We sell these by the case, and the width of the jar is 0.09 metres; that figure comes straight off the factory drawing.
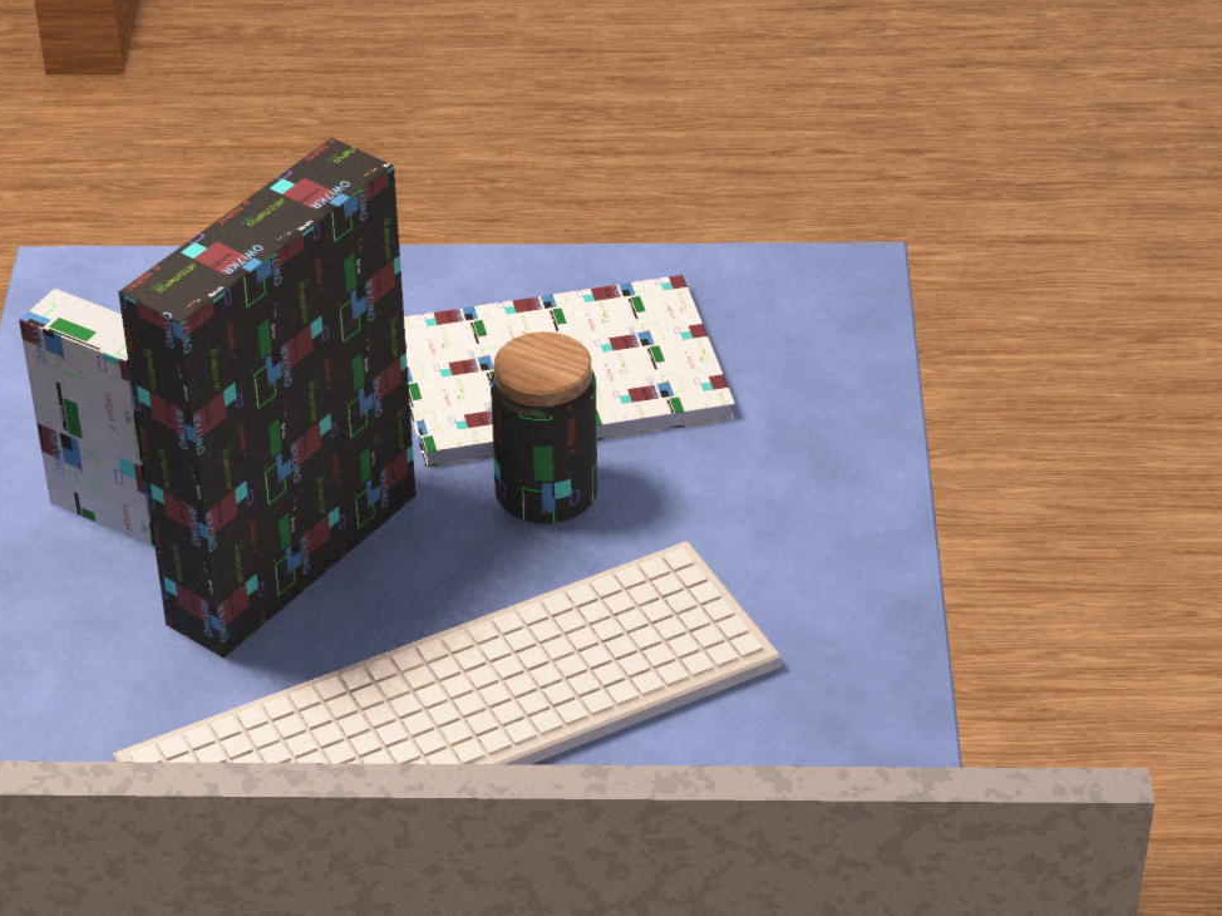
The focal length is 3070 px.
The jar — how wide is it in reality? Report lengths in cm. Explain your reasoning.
Real span = 9.0 cm (as stated)
So the width is 9.0 cm.
